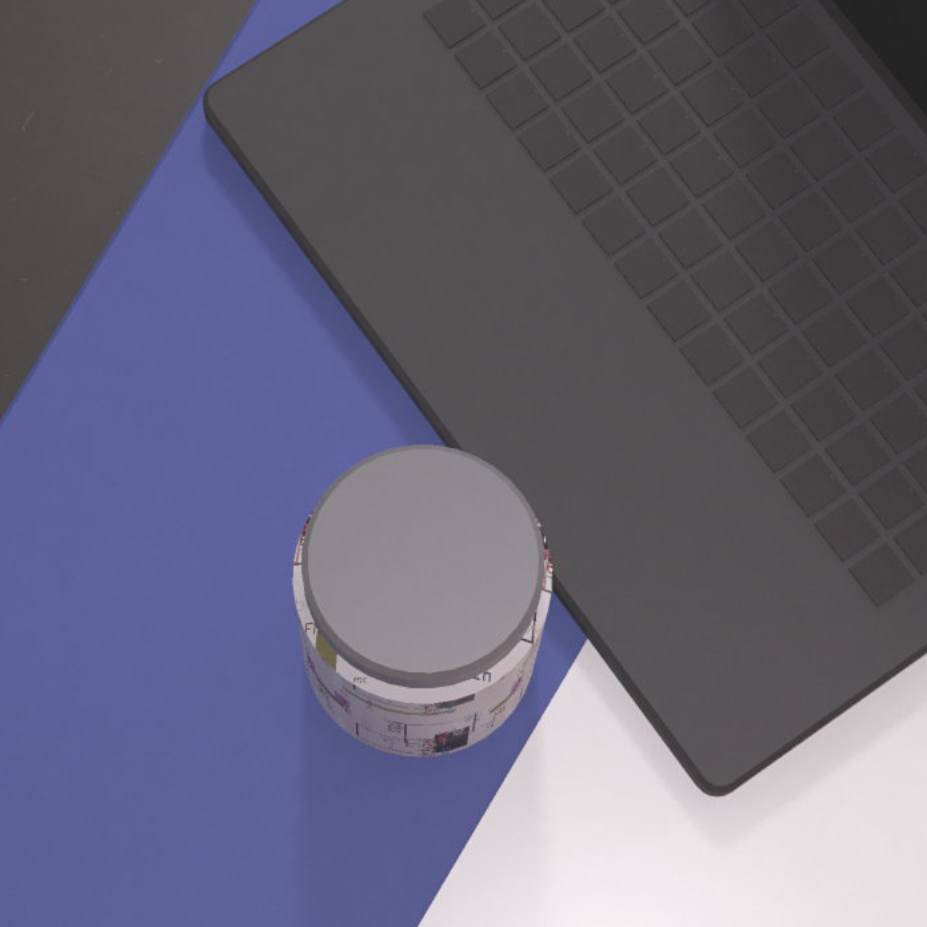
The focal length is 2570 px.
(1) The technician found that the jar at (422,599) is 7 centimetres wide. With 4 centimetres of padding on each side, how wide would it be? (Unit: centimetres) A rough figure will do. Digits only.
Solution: 15
